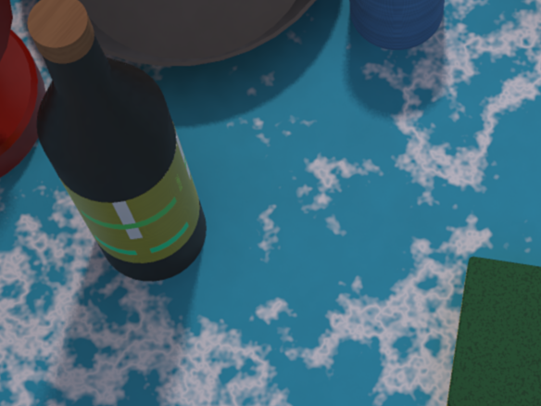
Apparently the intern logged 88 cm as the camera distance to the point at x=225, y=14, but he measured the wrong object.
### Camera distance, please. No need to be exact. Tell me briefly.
The range from the camera to the point at x=225, y=14 is 102 cm.

